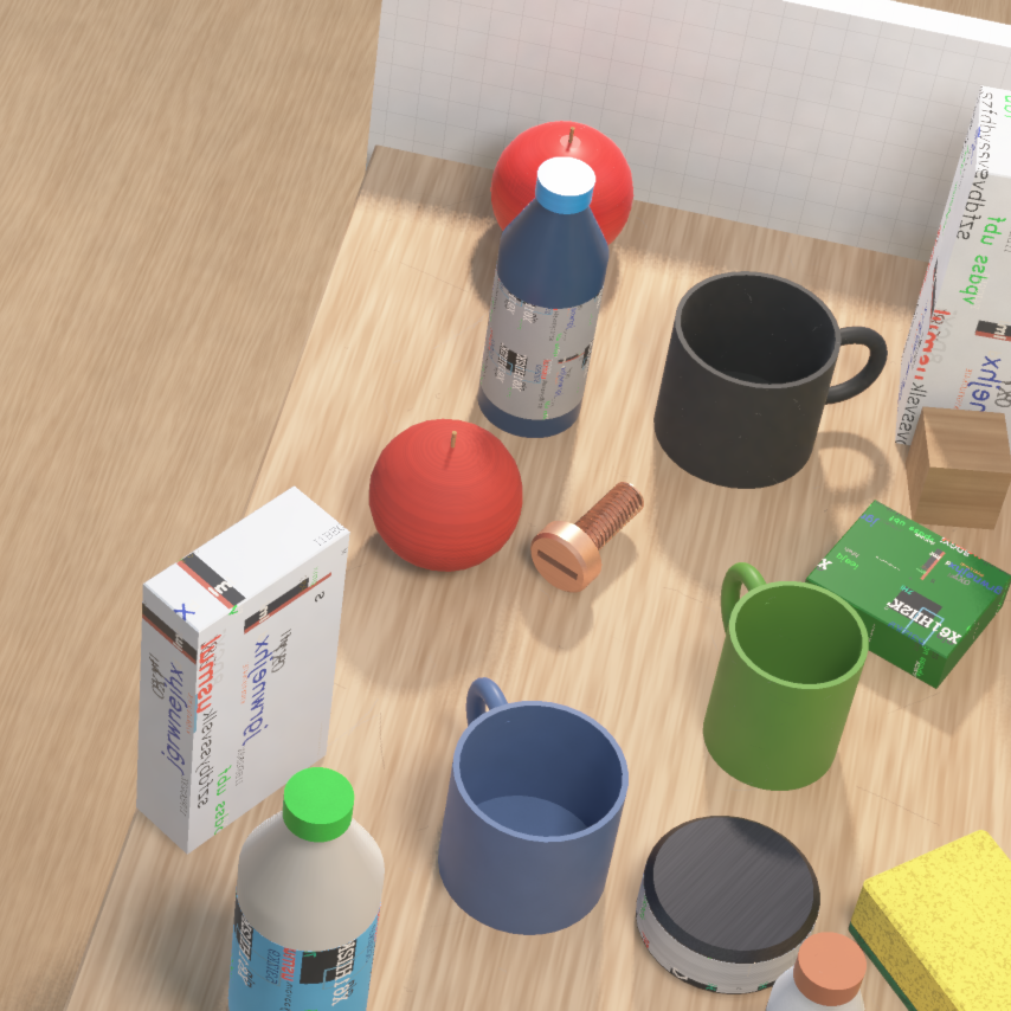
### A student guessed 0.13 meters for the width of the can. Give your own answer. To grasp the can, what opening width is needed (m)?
roughly 0.08 meters

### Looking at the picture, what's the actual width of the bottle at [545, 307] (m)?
roughly 0.06 meters

